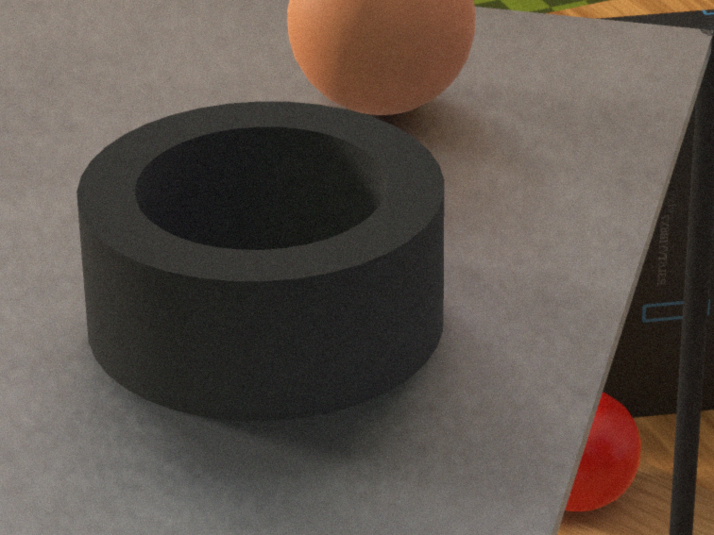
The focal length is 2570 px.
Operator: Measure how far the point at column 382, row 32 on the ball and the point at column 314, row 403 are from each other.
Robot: 17.2 cm or so.
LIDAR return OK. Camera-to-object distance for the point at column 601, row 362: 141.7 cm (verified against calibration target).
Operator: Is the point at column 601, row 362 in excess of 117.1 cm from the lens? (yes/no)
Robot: yes
